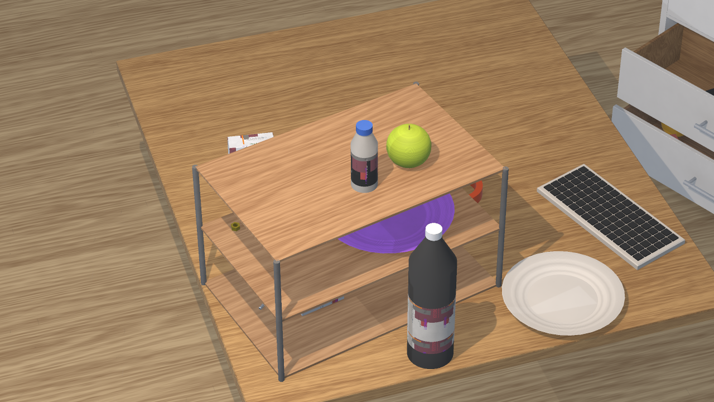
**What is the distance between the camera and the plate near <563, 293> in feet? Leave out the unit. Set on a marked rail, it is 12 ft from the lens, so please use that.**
12

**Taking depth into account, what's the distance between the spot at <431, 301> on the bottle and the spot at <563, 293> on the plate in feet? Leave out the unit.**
1.2

